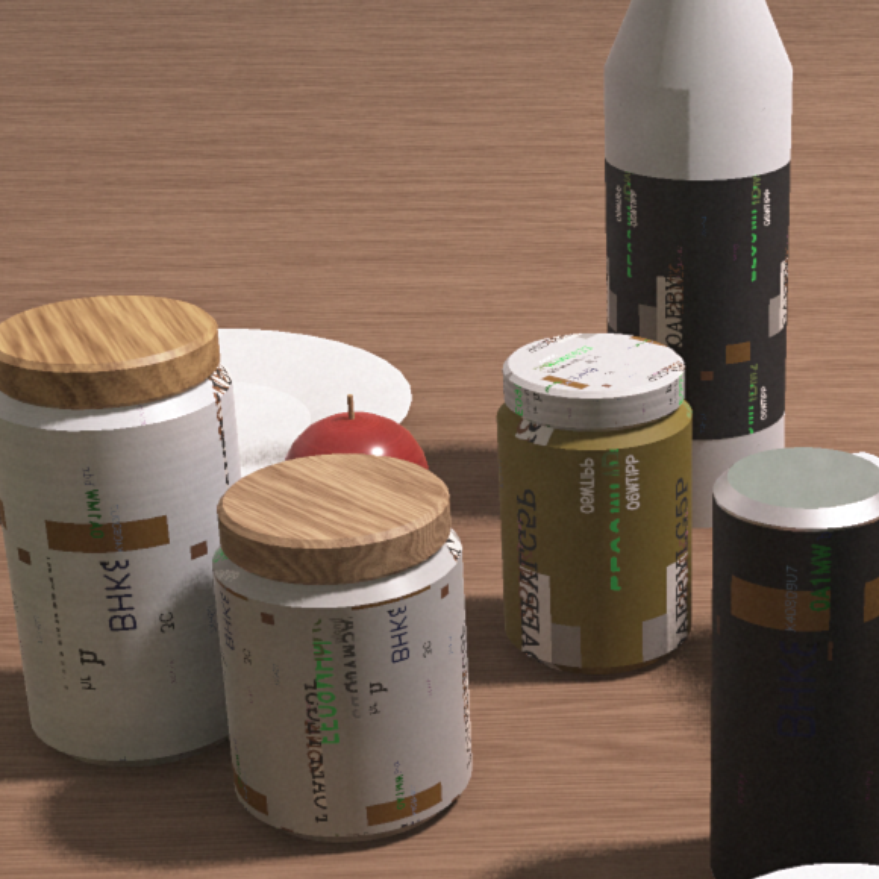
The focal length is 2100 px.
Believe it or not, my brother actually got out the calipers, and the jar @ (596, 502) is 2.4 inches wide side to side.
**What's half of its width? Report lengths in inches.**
1.2 inches

